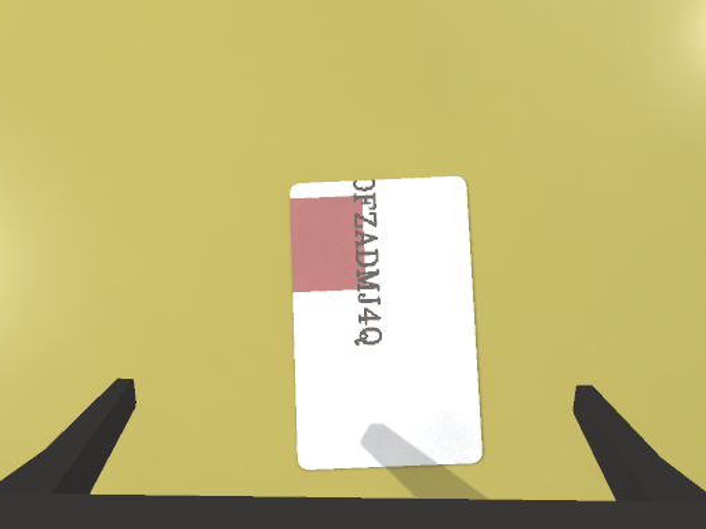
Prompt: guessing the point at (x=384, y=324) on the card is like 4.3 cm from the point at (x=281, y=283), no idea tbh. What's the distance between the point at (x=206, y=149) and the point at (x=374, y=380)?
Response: 8.8 cm.

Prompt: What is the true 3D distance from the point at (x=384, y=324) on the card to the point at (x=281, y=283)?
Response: 3.3 cm.

